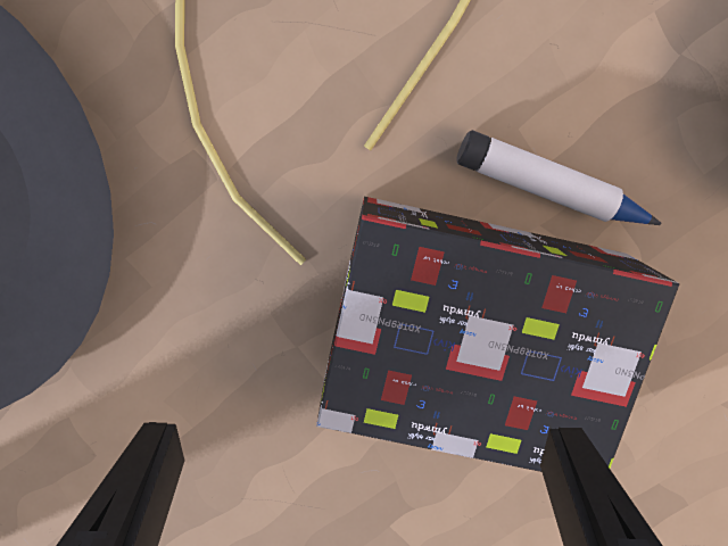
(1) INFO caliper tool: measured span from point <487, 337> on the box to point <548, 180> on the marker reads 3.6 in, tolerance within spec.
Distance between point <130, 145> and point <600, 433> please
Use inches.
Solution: 11.6 in
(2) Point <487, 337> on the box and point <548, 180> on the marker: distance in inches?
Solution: 3.6 in
